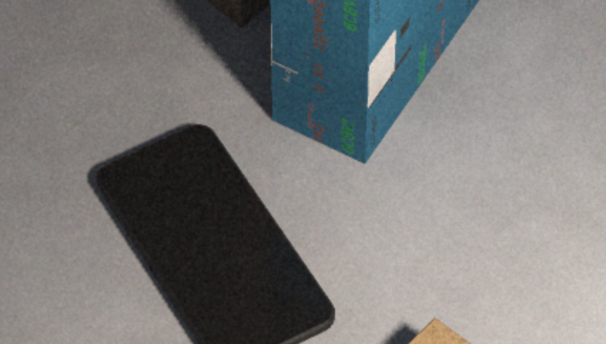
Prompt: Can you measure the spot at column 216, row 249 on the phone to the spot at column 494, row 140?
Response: That's roughly 0.18 m.

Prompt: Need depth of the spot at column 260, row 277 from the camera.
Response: I'd estimate 1.61 m.

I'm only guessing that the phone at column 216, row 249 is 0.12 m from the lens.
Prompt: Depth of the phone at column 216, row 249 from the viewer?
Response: Close to 1.63 m.

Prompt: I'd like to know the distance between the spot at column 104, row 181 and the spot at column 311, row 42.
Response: It's about 0.15 m.

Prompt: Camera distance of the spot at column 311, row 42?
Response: Around 1.6 m.

